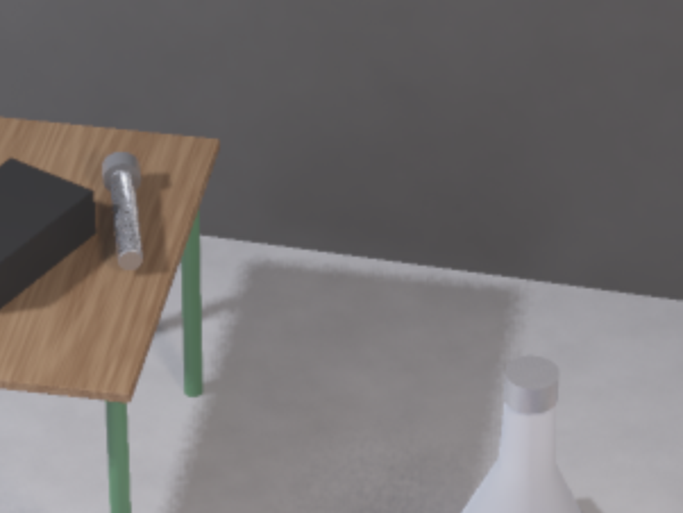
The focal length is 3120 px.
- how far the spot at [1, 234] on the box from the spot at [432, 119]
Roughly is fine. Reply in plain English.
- Going straight from the spot at [1, 234] on the box to the spot at [432, 119] covers 0.4 m.
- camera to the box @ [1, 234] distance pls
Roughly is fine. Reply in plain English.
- Relative to the camera, the box @ [1, 234] sits at a depth of 1.9 m.
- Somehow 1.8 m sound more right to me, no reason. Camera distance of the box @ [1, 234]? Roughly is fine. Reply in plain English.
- Seen from the camera, the box @ [1, 234] lies at a depth of 1.9 m.
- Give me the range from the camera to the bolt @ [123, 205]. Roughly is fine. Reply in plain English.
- The depth of the bolt @ [123, 205] is 2 m.
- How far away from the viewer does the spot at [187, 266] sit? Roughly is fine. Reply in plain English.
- The distance from the camera to the spot at [187, 266] is 2.1 m.
